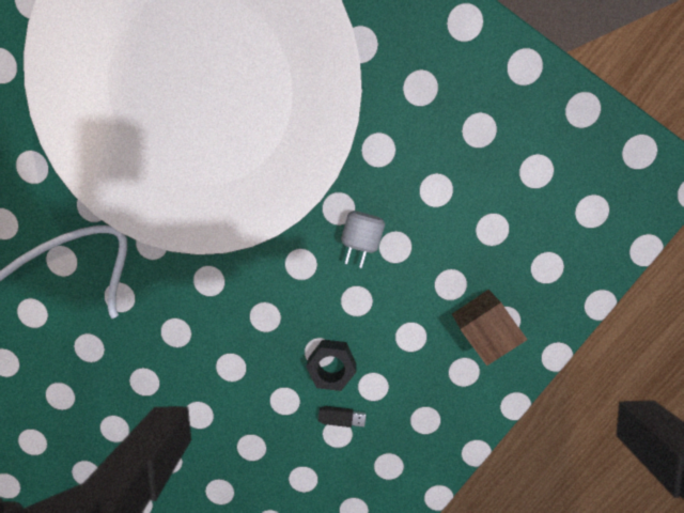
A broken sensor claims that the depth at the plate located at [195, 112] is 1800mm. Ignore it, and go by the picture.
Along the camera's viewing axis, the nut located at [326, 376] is 450mm out.
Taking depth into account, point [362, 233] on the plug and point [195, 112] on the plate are 171mm apart.
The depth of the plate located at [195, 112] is 411mm.
